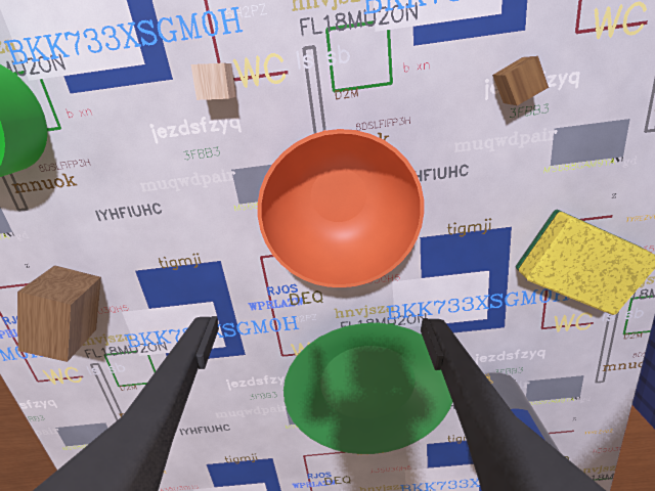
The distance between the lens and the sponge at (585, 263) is 0.352 meters.
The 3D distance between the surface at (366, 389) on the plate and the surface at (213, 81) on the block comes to 0.346 meters.
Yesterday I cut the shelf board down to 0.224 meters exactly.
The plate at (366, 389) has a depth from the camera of 0.441 meters.
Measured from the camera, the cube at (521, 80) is 0.292 meters away.
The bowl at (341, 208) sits 0.354 meters from the camera.
